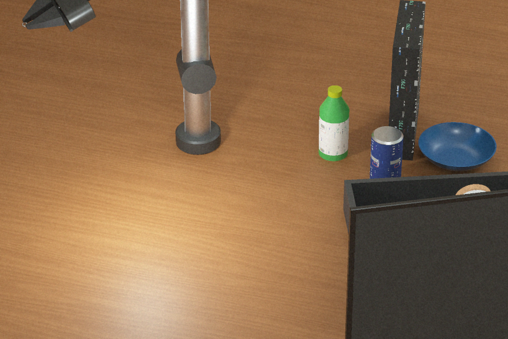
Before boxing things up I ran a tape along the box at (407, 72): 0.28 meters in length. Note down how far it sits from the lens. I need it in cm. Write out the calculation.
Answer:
Physical span = 28.0 cm (your figure)
Opposite edges: (402, 132), (410, 0)
Apparent span = sqrt((410 - 402)^2 + (132 - 0)^2) = 132 px
Focal length: about 1550 px
Depth = focal length * physical span / apparent span = 1550 * 28.0 / 132 = 328.8 cm
